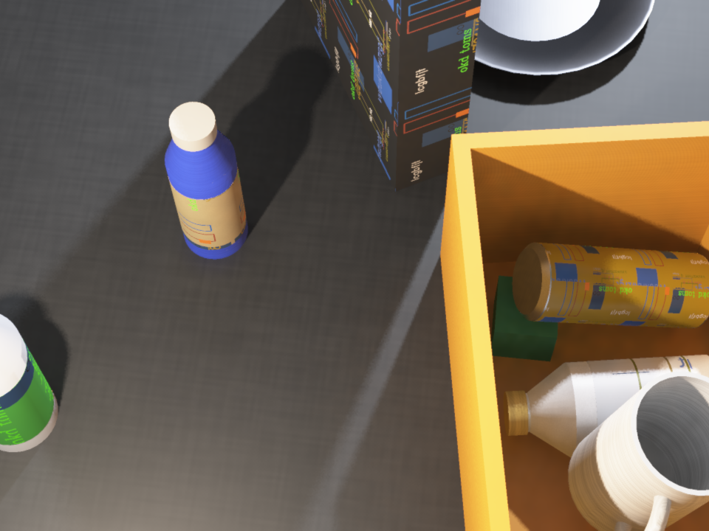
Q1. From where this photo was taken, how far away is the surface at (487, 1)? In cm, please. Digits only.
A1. 114.6

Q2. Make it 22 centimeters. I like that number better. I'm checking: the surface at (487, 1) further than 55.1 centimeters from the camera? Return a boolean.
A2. true

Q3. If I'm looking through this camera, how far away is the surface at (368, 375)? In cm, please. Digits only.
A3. 100.9

